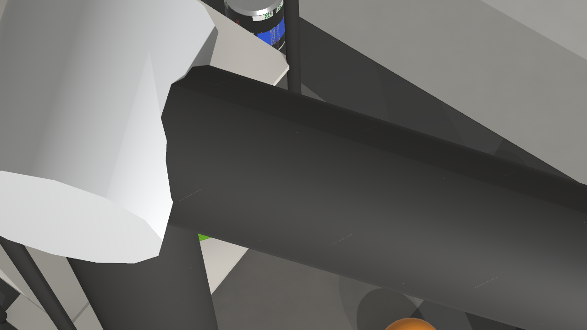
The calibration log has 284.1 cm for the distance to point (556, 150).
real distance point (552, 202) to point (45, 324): 113.9 cm
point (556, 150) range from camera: 284.1 cm
